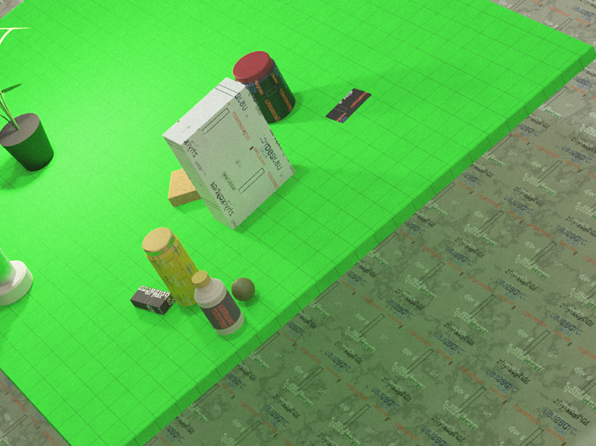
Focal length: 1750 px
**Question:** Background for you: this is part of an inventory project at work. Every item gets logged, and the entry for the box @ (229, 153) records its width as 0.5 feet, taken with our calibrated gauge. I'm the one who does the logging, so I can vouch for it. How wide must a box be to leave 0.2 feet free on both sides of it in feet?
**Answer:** 0.9 feet

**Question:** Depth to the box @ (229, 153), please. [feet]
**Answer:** 9.1 feet

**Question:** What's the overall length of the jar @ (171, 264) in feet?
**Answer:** 0.4 feet

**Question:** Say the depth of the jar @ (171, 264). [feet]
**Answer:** 8.8 feet

